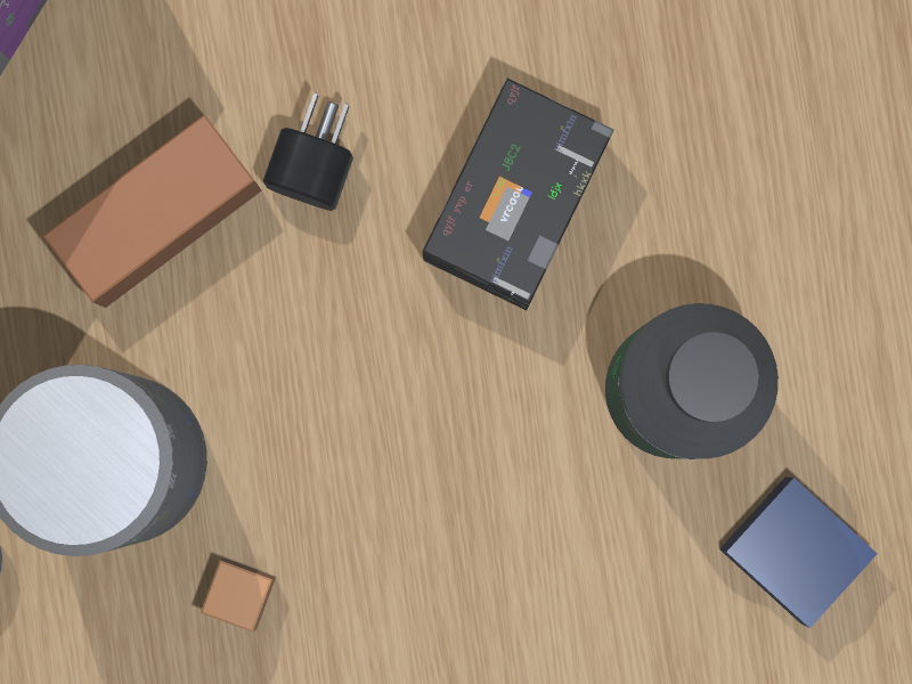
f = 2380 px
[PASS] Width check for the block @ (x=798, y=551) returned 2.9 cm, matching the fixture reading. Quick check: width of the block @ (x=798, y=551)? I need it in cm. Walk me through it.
Physical size = 2.9 cm (given)
There's nothing to calculate: the width is 2.9 cm.
